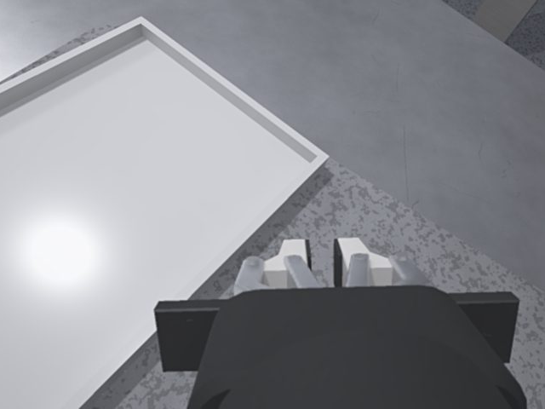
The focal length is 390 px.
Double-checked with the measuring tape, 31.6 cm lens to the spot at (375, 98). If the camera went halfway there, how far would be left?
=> 15.8 cm.
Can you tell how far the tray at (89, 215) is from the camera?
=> 22.5 cm.
